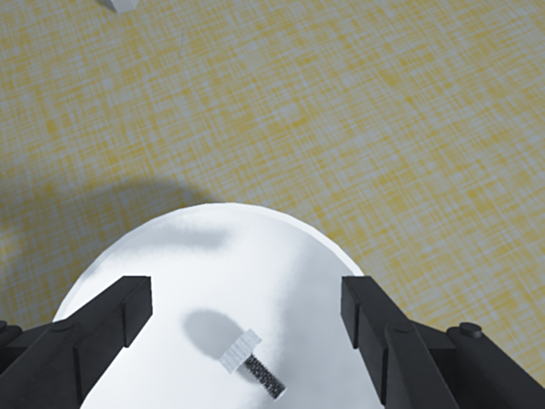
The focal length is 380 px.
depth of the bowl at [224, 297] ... 18 centimeters
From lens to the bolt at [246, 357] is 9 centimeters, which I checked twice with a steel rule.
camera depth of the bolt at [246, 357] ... 9 centimeters
